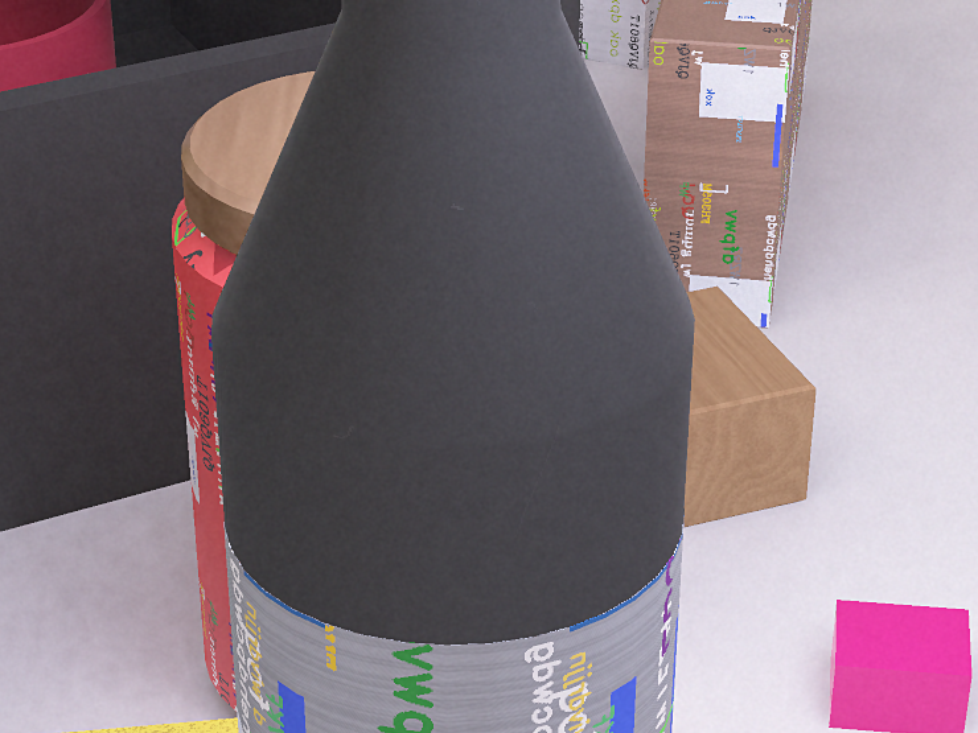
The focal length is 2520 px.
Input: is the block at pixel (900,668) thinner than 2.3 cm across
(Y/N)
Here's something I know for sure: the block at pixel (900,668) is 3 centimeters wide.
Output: N
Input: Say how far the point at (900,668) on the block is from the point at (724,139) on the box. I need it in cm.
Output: about 18.4 cm
